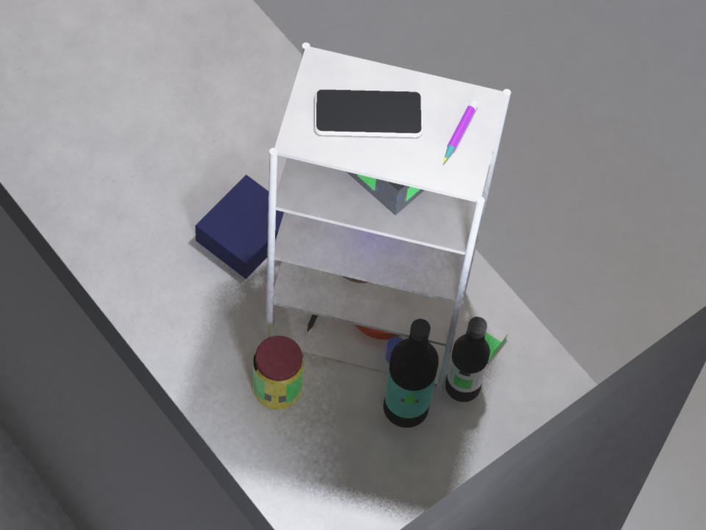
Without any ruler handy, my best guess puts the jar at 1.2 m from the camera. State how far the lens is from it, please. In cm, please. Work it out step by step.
Physical size: about 8.0 cm
Opposite edges: (253, 372), (303, 372)
Apparent size = 303 - 253 = 50 px
Focal length: about 1920 px
Distance from the camera = focal length * physical size / apparent size = 1920 * 8.0 / 50 = 307.2 cm
